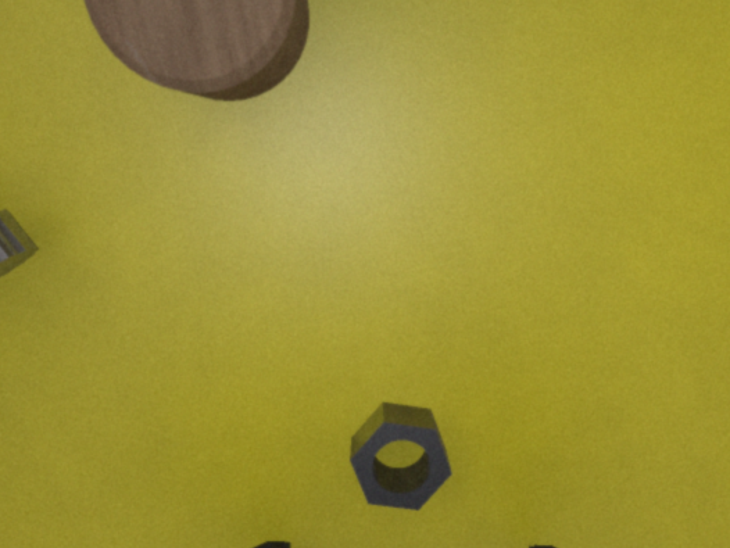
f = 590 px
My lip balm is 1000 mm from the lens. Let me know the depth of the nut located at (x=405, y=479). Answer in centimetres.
11.1
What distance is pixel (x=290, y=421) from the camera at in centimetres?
11.3
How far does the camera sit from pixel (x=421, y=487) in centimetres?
10.7
